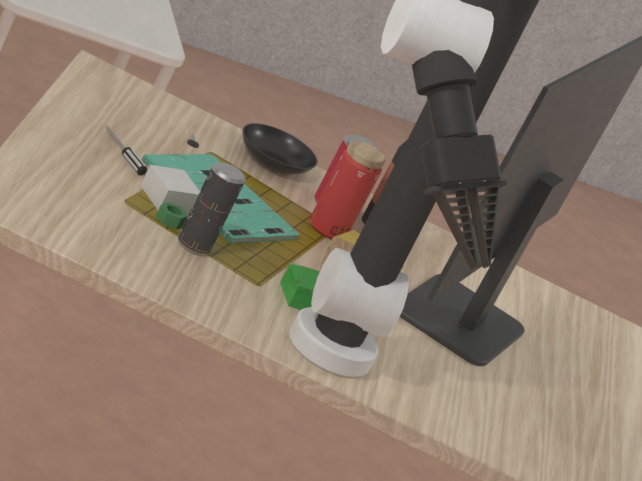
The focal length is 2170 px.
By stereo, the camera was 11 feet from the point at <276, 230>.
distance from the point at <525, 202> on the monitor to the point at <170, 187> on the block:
1.8 feet
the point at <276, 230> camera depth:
11 feet
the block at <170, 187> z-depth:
10.6 feet
